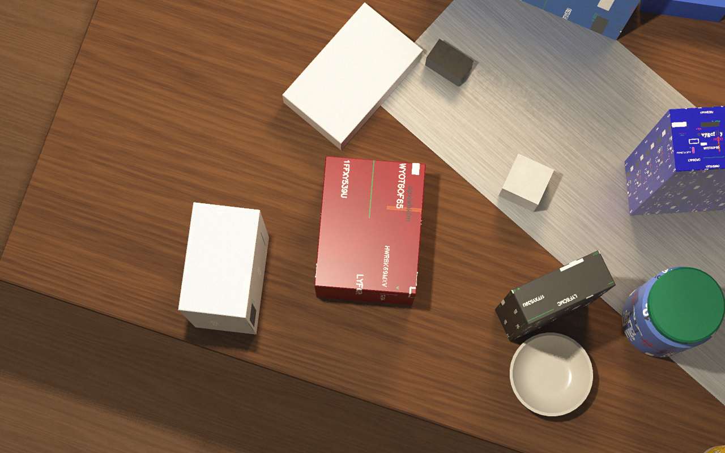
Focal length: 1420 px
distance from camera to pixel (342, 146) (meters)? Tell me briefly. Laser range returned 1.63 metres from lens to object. The camera is 1.63 metres from pixel (342, 146).
